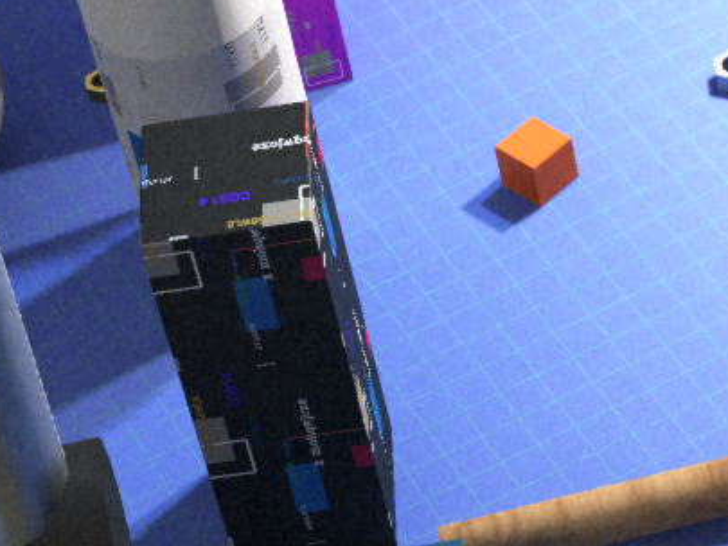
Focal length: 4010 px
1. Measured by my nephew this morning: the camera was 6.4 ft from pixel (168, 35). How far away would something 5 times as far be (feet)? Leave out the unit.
32
